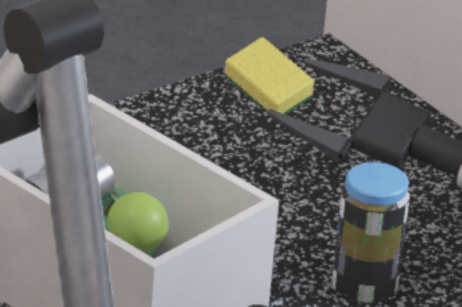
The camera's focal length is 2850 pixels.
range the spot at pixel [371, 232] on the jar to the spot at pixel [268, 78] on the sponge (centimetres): 26
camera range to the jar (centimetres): 326
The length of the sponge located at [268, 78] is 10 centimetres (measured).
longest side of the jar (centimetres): 17
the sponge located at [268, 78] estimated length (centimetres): 10
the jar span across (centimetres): 8
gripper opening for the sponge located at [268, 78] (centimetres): 7
